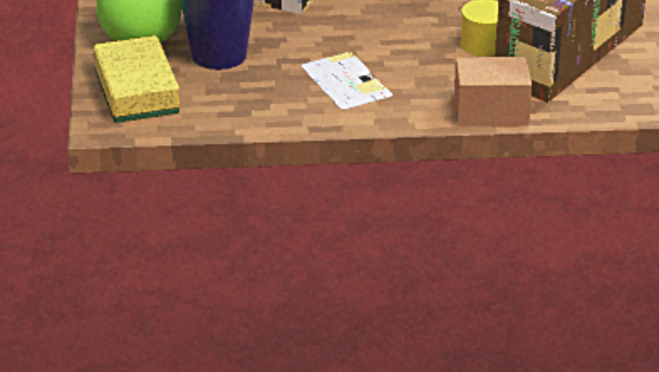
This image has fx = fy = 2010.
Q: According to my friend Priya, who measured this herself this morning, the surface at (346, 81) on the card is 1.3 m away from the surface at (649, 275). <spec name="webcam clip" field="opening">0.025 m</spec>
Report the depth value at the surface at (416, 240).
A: approx. 3.2 m
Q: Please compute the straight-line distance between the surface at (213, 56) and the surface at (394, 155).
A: approx. 0.2 m
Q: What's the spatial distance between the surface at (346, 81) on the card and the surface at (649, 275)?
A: 1.3 m
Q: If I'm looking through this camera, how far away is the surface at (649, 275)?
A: approx. 3.1 m
